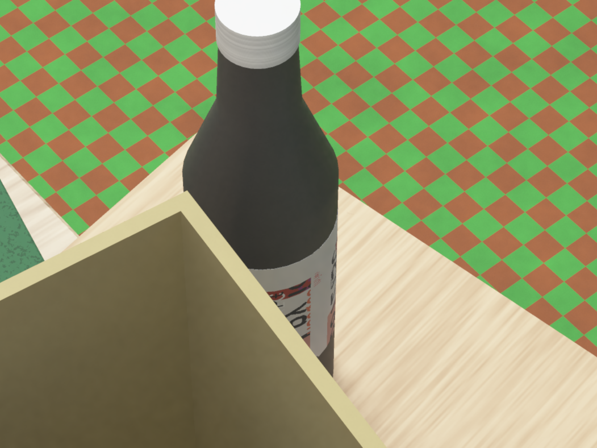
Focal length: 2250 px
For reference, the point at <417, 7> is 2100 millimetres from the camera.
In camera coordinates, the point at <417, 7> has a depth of 2100 millimetres.
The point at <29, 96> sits 2032 millimetres from the camera.
